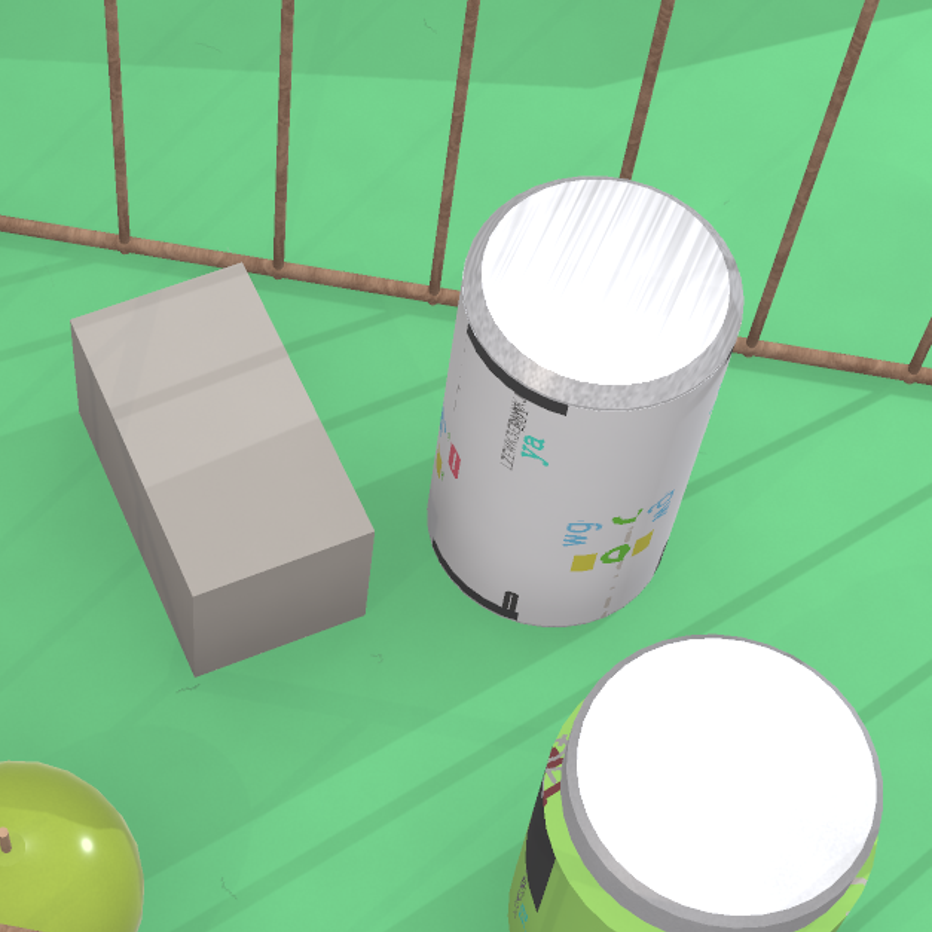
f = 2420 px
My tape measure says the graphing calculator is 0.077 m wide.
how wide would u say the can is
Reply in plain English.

Around 0.064 m, I'd say.

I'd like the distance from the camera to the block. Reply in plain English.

Roughly 0.626 m from the viewpoint.

